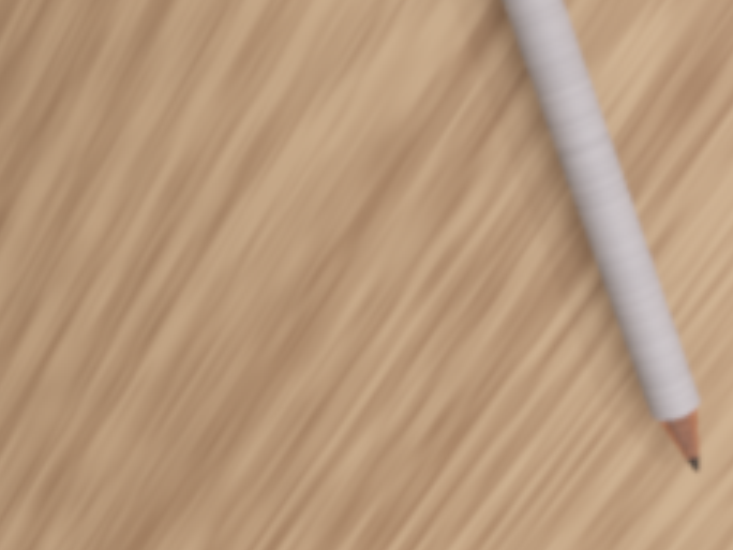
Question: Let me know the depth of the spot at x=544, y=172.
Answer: about 248 mm

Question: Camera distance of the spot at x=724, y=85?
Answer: about 242 mm

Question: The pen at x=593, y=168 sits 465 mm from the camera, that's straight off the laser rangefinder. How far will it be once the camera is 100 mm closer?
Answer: 365 mm

